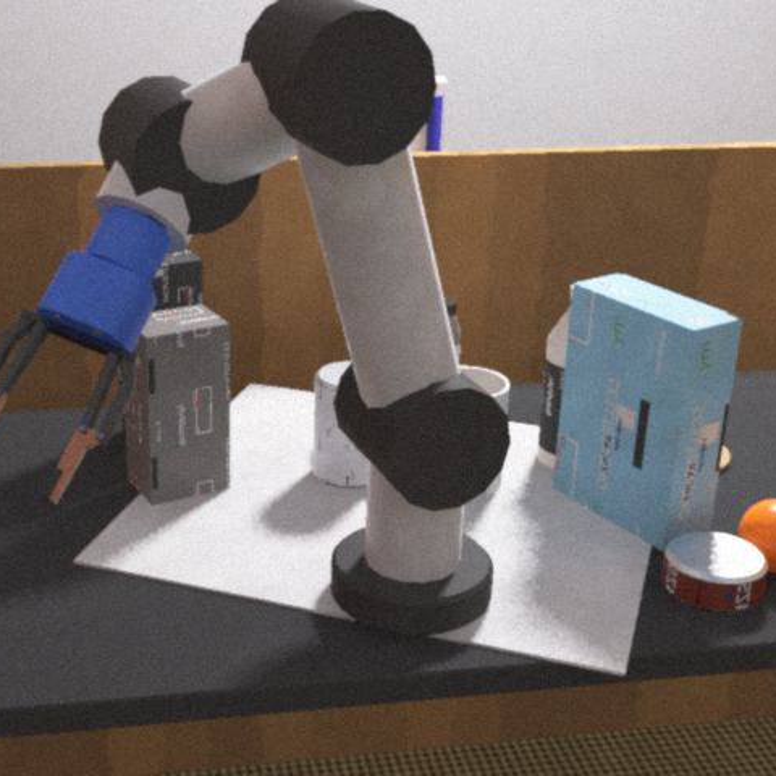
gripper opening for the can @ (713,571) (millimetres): 82
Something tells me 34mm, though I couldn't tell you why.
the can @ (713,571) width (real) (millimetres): 82
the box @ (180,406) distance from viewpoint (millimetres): 1239
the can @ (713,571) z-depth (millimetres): 1097
